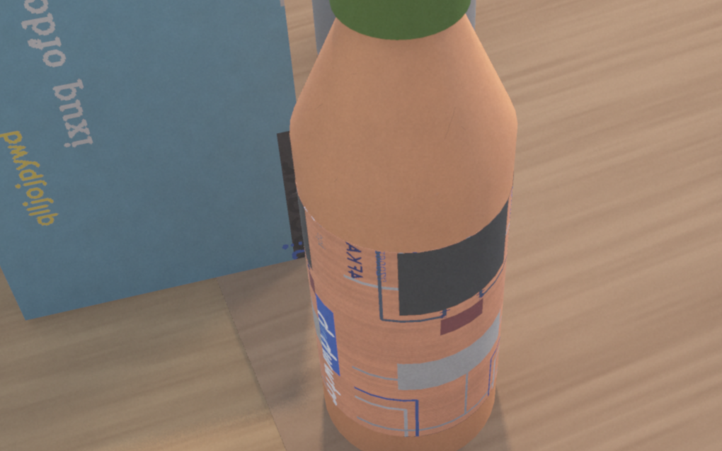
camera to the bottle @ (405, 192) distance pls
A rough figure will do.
9 in or so.
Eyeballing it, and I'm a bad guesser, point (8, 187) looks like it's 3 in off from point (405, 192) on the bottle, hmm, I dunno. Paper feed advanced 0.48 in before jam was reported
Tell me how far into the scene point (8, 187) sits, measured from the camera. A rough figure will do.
Looks like 12 in.
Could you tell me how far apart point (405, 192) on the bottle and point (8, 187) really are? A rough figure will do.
6 in
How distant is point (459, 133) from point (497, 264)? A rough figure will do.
I'd say 2 in.
